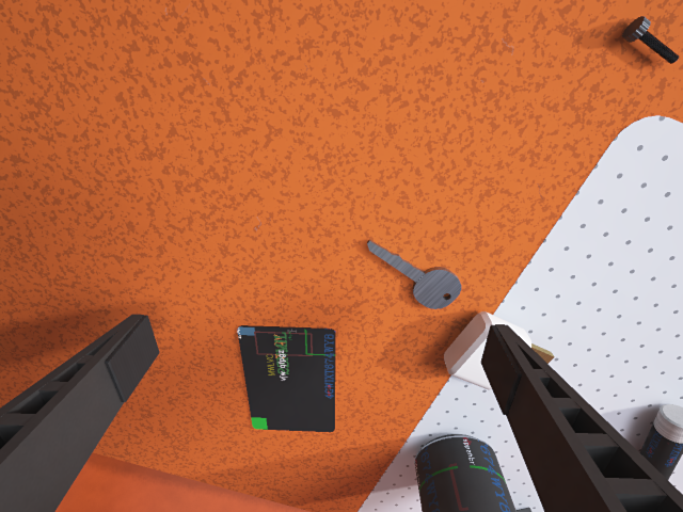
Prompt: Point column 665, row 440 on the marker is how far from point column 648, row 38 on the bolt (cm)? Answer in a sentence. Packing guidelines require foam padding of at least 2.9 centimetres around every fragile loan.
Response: Between point column 648, row 38 on the bolt and point column 665, row 440 on the marker, the distance is 21.6 cm.

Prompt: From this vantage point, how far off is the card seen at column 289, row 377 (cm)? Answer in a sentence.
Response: The depth of the card seen at column 289, row 377 is 20.8 cm.

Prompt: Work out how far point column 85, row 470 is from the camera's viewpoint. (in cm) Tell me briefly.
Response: Point column 85, row 470 sits 53.6 cm from the camera.

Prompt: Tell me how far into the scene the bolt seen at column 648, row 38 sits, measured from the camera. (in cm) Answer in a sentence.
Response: The depth of the bolt seen at column 648, row 38 is 12.1 cm.

